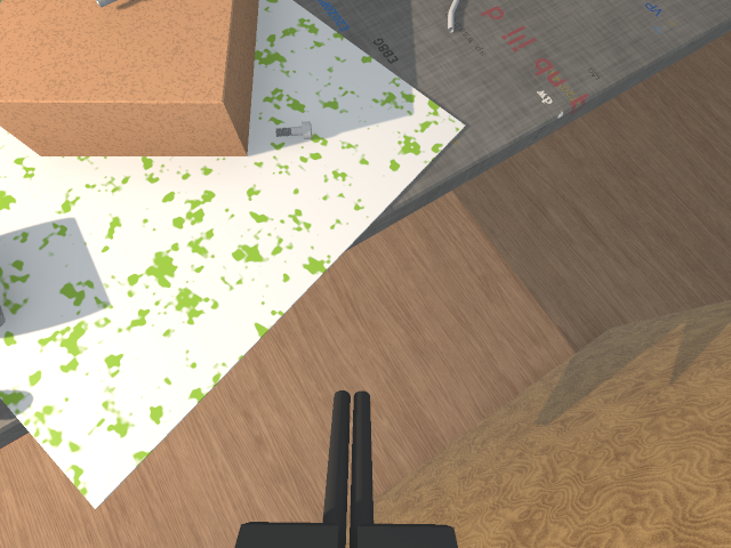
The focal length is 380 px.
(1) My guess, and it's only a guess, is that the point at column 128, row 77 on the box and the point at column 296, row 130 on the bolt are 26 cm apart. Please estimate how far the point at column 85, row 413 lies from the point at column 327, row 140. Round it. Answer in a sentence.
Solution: As the crow flies, the point at column 85, row 413 to the point at column 327, row 140 is 22 cm.
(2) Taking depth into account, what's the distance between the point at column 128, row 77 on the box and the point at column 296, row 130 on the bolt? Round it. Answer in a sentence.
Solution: From the point at column 128, row 77 on the box to the point at column 296, row 130 on the bolt it is 10 cm.
